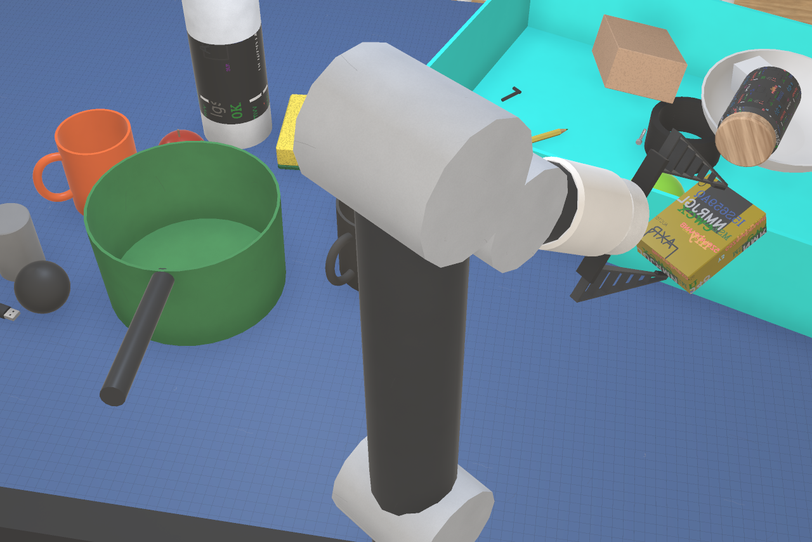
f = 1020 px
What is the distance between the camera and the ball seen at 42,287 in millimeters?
1056

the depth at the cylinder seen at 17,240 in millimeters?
1087

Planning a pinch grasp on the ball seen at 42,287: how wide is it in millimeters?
55

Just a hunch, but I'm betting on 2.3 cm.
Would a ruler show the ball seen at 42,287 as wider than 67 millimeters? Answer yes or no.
no

